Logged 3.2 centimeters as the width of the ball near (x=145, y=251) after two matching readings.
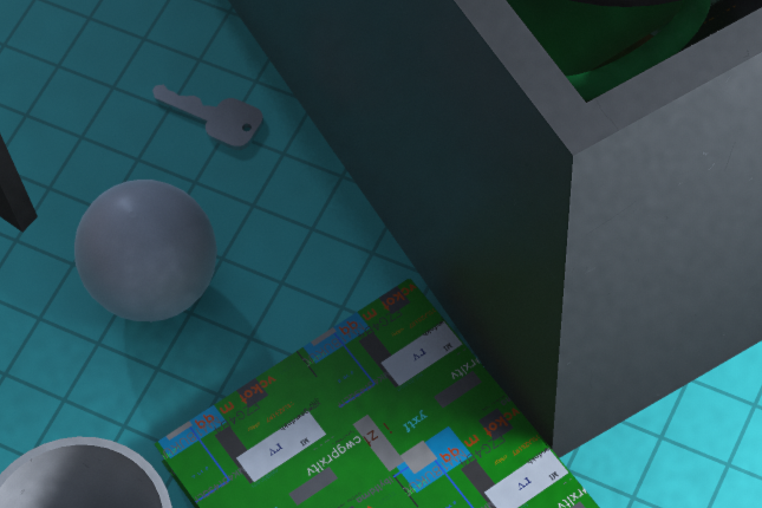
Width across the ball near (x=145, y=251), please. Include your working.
True size = 3.2 cm (given)
So the width is 3.2 cm.
